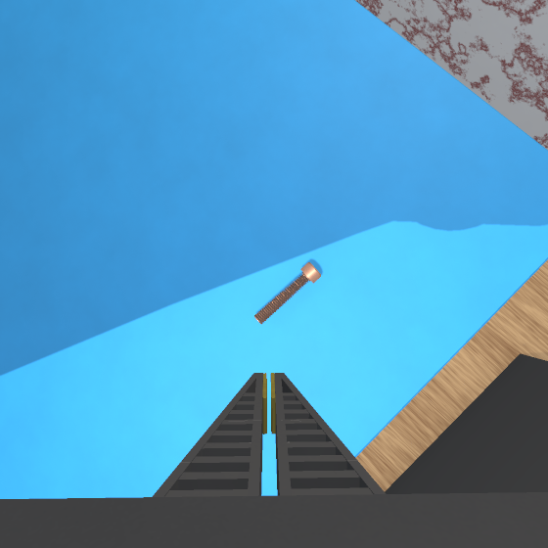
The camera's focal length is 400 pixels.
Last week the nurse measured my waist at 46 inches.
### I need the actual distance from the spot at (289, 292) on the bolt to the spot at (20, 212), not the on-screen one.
12.3 inches

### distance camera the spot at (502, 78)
27.2 inches

